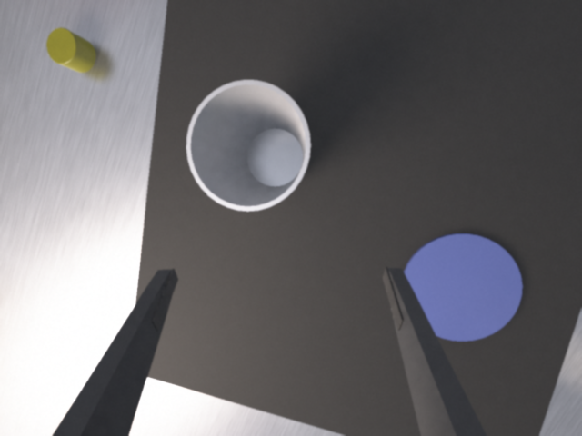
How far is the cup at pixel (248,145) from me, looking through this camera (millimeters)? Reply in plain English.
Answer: Looks like 293 millimetres.
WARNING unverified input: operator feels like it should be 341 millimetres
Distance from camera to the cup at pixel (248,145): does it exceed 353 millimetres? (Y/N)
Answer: N
